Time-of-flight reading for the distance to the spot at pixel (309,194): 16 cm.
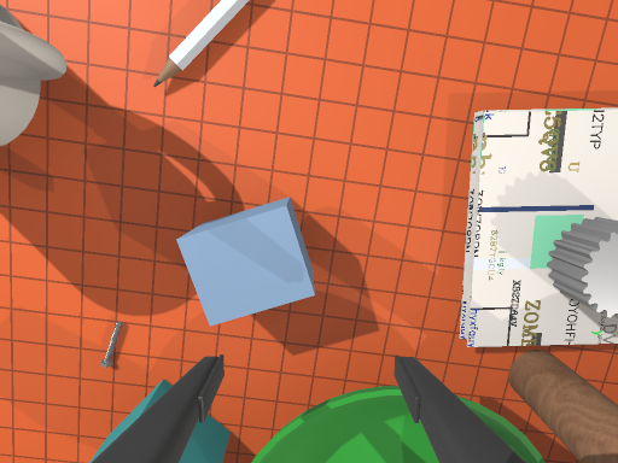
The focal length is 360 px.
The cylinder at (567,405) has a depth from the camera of 14 cm.
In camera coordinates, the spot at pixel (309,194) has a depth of 16 cm.
